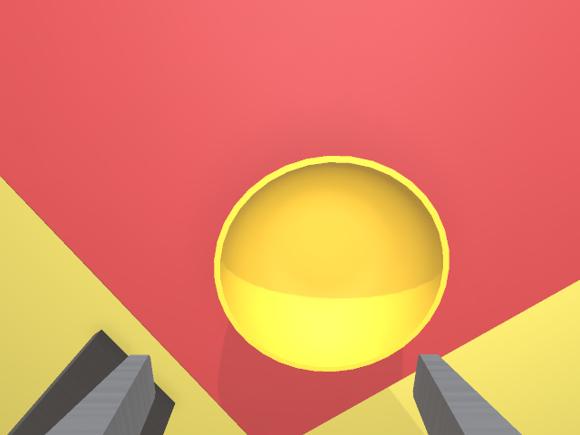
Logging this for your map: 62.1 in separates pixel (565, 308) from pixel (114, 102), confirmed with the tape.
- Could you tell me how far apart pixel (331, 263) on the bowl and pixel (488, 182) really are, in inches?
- 4.5 in
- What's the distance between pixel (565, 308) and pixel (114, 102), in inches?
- 62.1 in
